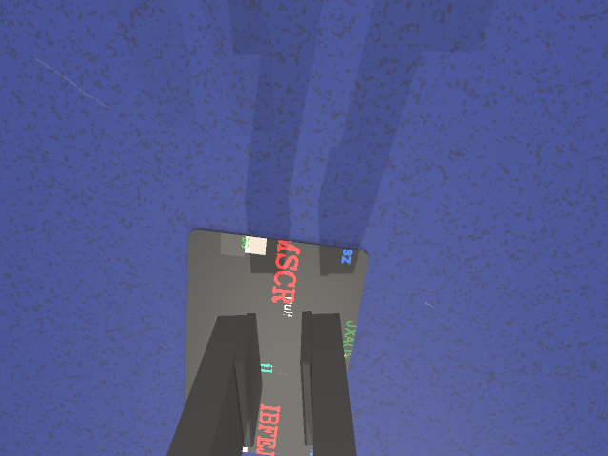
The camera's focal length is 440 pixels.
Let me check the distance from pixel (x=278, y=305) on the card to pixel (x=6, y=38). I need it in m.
0.103 meters
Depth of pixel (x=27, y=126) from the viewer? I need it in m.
0.122 meters
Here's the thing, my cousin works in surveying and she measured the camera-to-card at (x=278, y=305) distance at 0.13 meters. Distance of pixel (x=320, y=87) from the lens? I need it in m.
0.108 meters
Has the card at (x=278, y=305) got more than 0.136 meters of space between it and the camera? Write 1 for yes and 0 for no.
0
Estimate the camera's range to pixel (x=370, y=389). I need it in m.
0.141 meters
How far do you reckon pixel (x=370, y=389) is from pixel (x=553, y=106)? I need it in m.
0.096 meters
